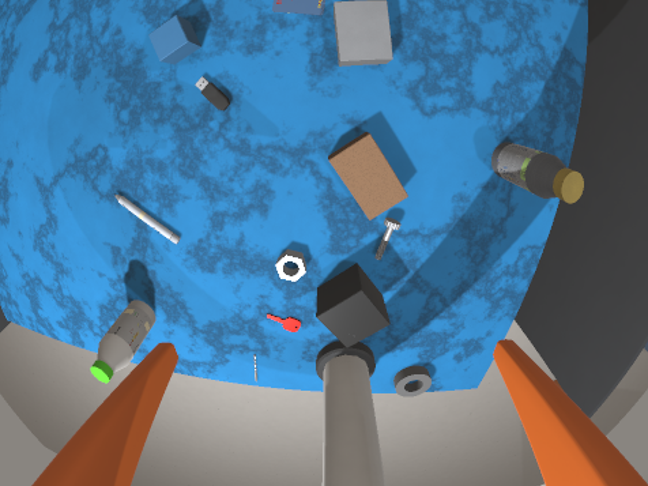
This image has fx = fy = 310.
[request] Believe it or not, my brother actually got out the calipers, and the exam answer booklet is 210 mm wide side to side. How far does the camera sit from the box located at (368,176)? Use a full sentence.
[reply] The camera sees the box located at (368,176) at a depth of 301 mm.
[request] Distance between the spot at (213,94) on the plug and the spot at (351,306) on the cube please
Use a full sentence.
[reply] A straight line from the spot at (213,94) on the plug to the spot at (351,306) on the cube would be 274 mm long.
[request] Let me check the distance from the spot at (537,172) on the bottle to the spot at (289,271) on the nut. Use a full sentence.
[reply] A string stretched from the spot at (537,172) on the bottle to the spot at (289,271) on the nut would measure 297 mm.
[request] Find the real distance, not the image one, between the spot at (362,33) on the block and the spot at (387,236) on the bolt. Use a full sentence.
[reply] A straight line from the spot at (362,33) on the block to the spot at (387,236) on the bolt would be 220 mm long.
